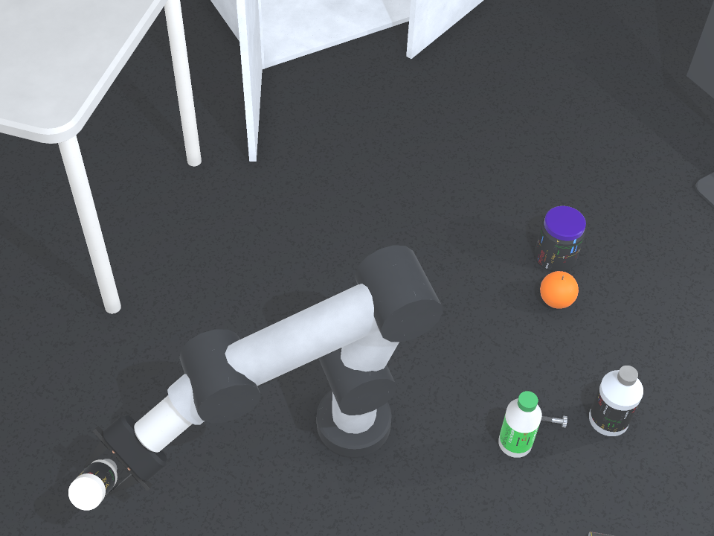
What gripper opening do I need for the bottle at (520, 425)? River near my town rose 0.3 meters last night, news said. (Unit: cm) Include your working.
Distance ≈ 161.8 cm
Edges: (504, 418), (537, 429)
Size in the image = √((537 - 504)² + (429 - 418)²) = 35 px
Focal length ≈ 1030 px
Physical size = distance · size in the image / focal length = 161.8 · 35 / 1030 = 5.5 cm
